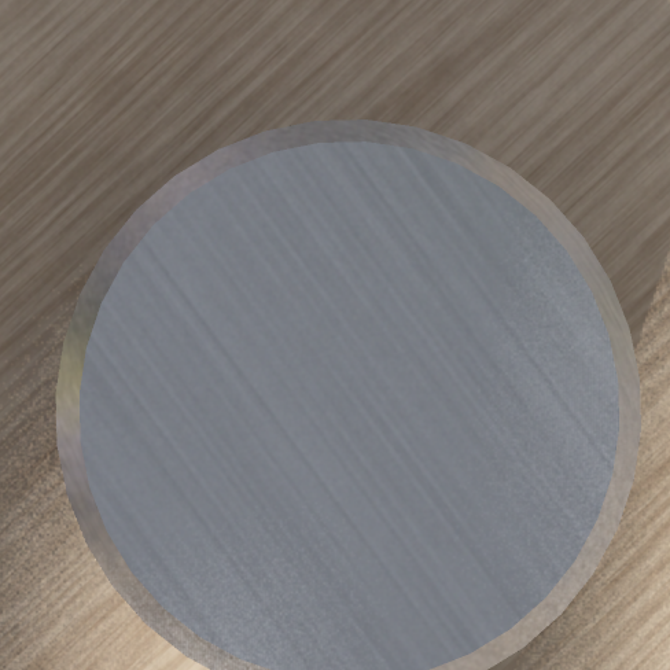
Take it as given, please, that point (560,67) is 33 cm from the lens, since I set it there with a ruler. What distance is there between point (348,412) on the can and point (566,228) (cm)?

5.4 cm

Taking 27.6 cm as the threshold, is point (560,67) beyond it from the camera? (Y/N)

Y

